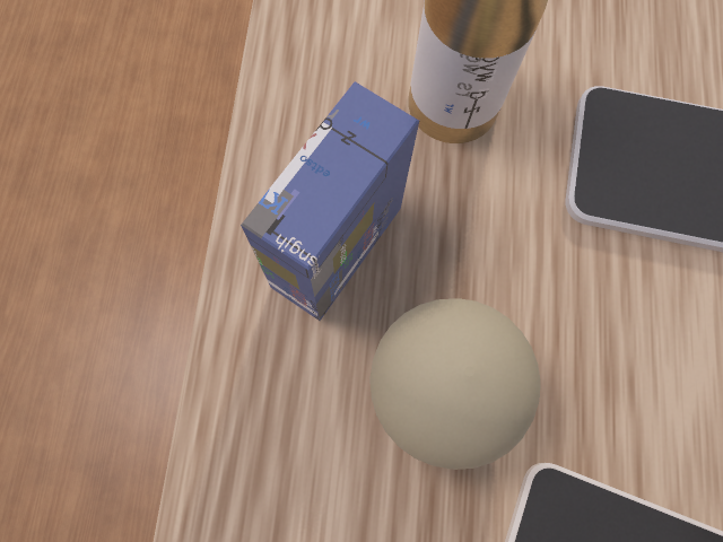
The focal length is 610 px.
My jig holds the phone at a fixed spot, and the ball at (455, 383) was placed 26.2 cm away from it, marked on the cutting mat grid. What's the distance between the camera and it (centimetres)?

26.2 cm

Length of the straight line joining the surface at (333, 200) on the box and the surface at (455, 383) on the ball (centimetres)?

9.5 cm

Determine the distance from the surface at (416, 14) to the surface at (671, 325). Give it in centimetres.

25.9 cm

